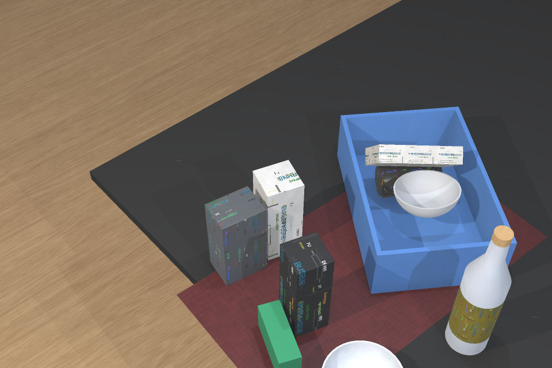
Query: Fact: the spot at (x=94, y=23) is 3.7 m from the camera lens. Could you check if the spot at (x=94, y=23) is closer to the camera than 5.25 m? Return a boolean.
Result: true
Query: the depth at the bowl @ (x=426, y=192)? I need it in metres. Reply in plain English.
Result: It's 1.78 m away.
